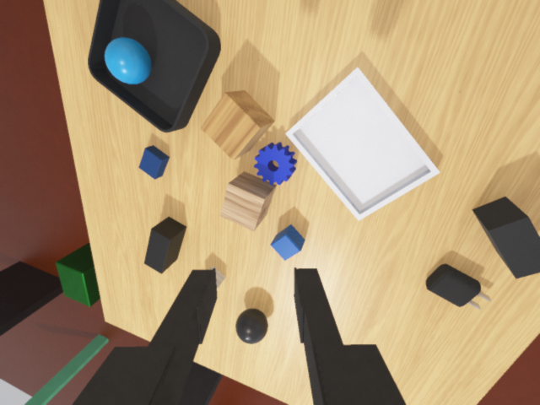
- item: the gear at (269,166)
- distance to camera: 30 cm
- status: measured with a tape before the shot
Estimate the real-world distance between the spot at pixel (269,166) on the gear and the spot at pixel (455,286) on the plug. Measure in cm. 22.7 cm
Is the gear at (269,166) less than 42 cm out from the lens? Yes
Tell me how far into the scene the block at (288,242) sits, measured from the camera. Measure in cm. 31.5 cm
